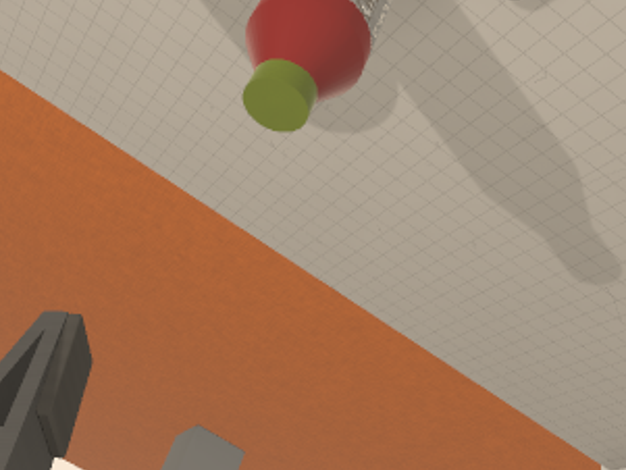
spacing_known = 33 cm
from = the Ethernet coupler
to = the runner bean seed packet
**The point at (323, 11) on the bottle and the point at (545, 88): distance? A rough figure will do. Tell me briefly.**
It comes to 17 cm.

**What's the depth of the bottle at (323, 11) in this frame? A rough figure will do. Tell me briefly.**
Looks like 32 cm.

